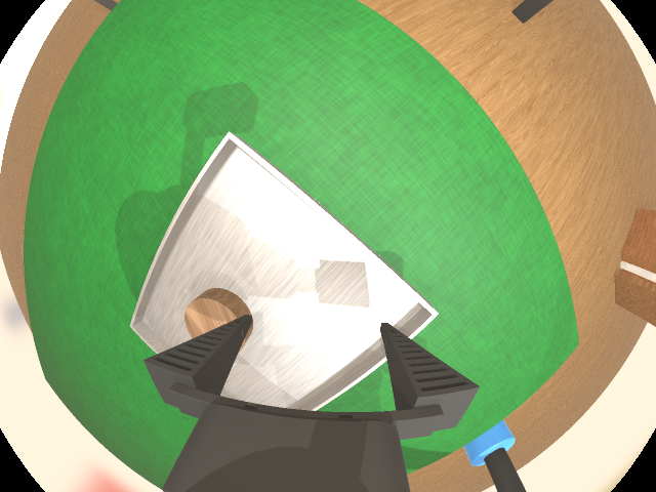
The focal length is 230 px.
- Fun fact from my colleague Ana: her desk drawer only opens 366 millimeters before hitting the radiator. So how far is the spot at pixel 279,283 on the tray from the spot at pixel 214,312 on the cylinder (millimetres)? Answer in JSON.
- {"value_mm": 54}
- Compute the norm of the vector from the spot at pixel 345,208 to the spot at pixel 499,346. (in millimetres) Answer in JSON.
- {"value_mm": 212}
